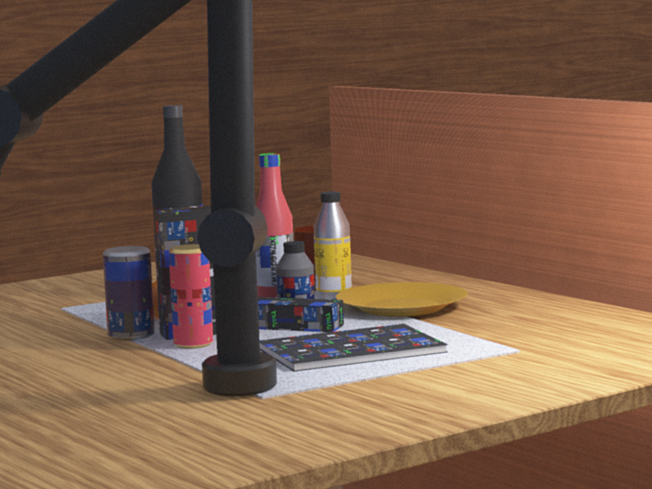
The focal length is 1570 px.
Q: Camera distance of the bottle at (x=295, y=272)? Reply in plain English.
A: Approximately 7.3 feet.
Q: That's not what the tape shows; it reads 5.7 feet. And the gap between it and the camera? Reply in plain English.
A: The depth is 5.7 feet.
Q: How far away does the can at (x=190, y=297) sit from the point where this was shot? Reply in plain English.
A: That's 5.3 feet.
